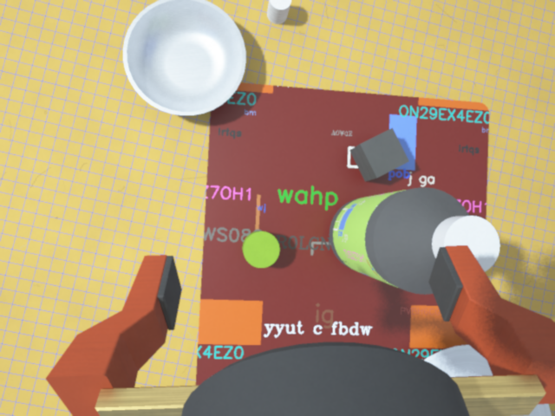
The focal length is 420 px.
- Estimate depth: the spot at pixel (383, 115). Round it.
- Looks like 39 cm.
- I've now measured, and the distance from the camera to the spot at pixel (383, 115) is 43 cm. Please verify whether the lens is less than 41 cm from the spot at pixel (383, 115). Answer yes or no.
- no
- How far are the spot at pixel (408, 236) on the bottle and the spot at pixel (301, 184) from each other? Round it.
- Straight line: 17 cm.
